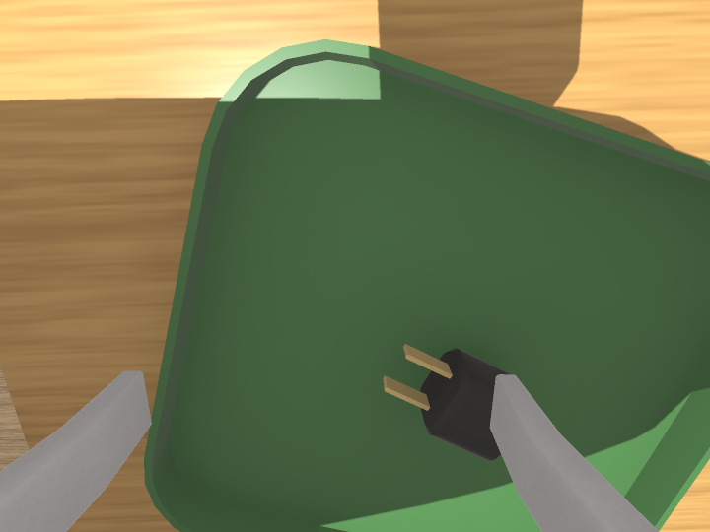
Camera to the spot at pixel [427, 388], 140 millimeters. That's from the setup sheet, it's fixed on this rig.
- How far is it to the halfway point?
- 70 millimeters.
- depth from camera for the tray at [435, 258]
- 132 millimeters.
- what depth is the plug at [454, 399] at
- 123 millimeters.
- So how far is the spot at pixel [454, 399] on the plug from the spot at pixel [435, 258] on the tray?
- 41 millimeters.
